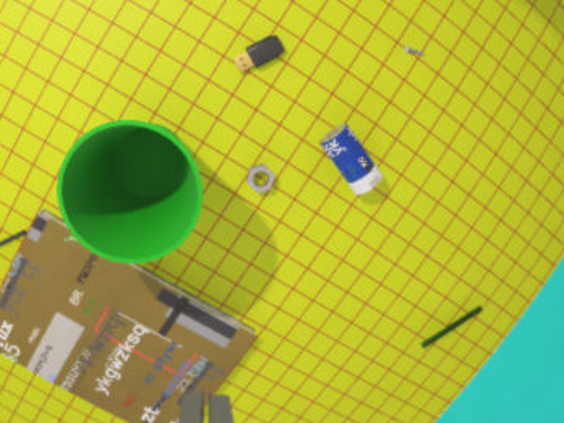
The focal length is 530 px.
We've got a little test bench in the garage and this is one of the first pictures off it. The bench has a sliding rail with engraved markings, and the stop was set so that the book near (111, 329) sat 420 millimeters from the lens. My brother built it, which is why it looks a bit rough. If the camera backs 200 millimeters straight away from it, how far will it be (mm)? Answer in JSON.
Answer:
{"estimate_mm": 620}
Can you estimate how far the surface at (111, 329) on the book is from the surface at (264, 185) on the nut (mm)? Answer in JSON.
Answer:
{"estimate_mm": 176}
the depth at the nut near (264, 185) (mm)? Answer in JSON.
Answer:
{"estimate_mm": 409}
